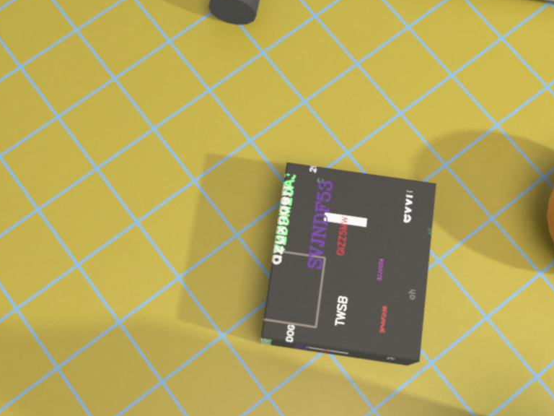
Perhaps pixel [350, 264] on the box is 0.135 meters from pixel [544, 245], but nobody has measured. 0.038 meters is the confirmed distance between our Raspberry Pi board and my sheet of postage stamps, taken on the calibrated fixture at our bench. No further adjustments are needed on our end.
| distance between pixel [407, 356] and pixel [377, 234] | 0.06 meters |
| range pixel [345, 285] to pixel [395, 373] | 0.057 meters |
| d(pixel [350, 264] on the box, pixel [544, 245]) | 0.112 meters |
